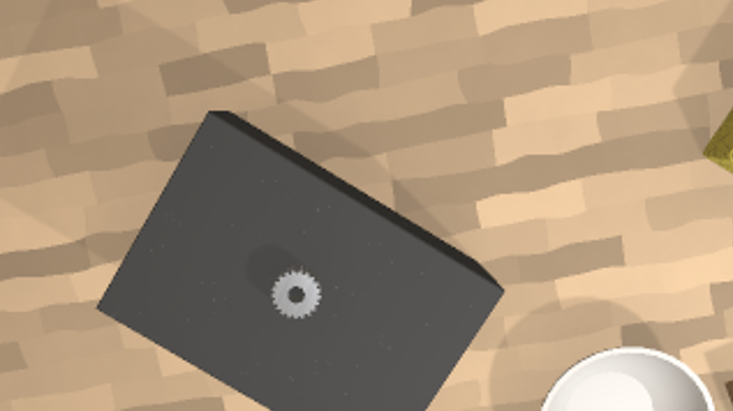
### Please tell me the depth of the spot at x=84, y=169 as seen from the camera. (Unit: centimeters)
44.3 cm

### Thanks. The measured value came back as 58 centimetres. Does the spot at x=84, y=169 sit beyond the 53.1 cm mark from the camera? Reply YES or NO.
YES

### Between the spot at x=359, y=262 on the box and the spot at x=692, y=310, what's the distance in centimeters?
27.5 cm

